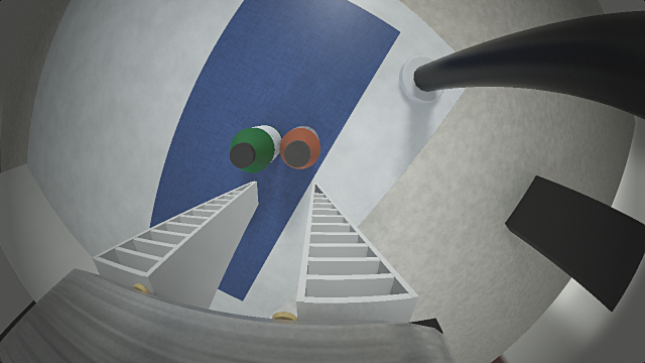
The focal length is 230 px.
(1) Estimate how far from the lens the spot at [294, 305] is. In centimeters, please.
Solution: 152.8
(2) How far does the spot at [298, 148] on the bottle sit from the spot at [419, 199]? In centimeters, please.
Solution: 125.3
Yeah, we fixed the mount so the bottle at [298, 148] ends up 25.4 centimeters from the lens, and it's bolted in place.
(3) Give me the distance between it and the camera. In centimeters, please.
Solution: 25.4
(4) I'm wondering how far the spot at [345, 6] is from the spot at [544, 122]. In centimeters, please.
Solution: 198.7
